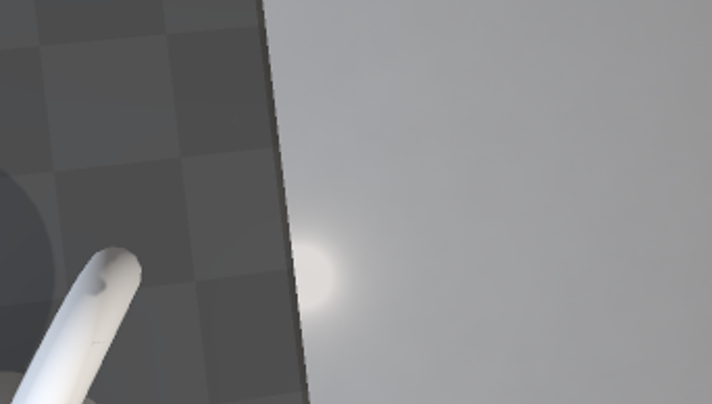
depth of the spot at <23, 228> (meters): 0.195
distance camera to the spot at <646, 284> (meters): 1.032
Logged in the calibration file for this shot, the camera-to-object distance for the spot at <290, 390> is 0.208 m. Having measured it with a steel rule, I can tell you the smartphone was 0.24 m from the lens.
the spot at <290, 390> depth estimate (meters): 0.208
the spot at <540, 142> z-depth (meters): 1.008
